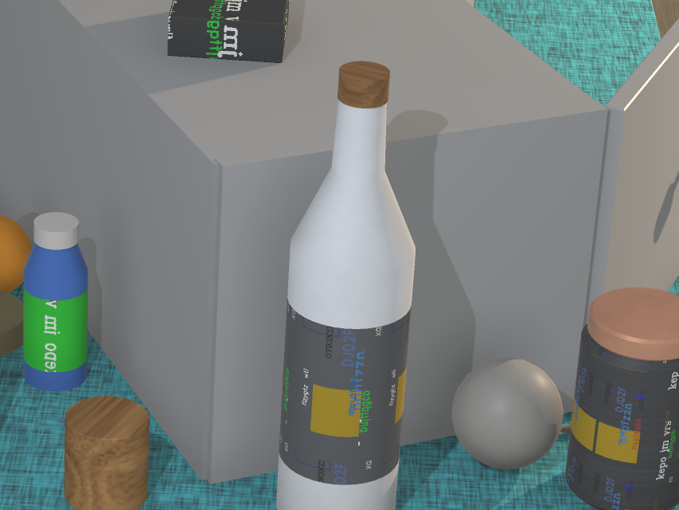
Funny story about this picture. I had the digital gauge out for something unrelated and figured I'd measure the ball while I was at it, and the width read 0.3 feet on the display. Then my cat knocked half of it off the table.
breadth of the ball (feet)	0.3
